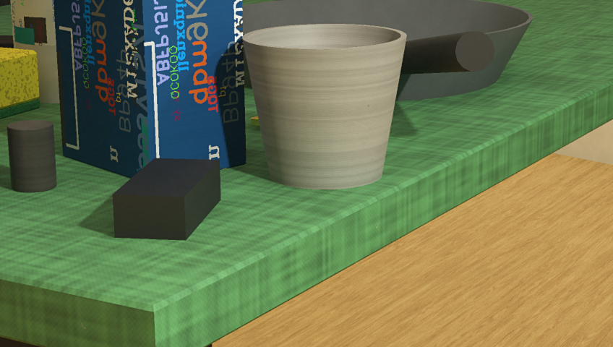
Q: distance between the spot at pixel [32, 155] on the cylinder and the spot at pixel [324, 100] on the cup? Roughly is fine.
6 inches
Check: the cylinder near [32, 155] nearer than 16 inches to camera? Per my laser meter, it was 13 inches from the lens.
yes
